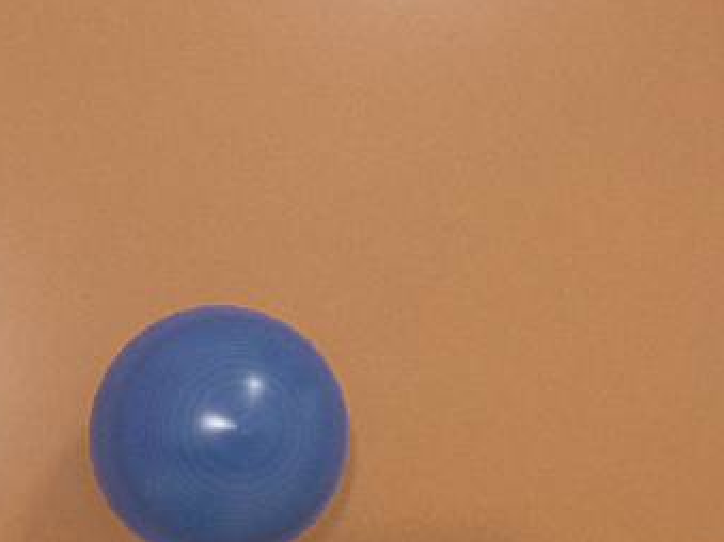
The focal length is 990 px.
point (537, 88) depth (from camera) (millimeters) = 218
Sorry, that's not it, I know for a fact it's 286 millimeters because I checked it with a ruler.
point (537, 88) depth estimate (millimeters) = 286
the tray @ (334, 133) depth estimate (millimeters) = 265
